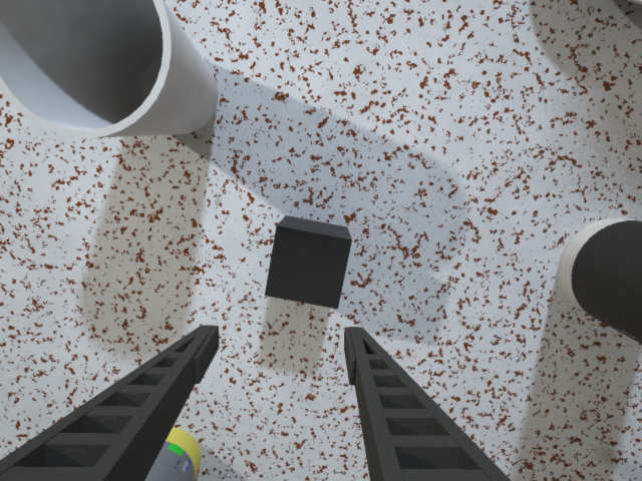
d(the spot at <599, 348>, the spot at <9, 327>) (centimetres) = 40.9
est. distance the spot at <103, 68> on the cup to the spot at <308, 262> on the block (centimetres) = 14.9
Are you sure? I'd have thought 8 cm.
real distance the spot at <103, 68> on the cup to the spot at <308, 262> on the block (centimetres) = 14.9
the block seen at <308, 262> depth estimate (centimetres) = 21.7
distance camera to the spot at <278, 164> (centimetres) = 25.6
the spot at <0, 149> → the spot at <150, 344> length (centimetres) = 15.9
